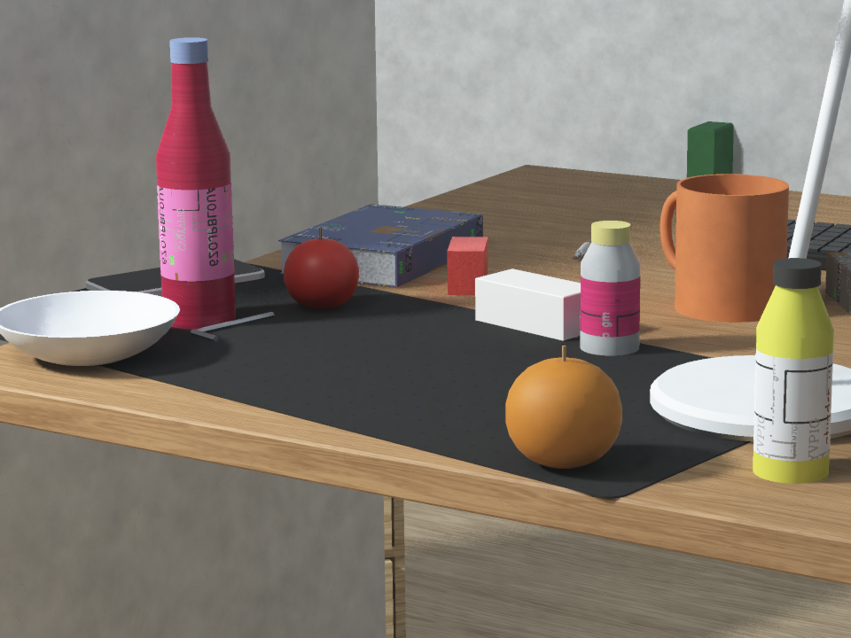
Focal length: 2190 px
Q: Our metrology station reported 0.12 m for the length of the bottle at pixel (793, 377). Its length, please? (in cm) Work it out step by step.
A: Actual span = 12.0 cm (your figure)
So the length is 12.0 cm.
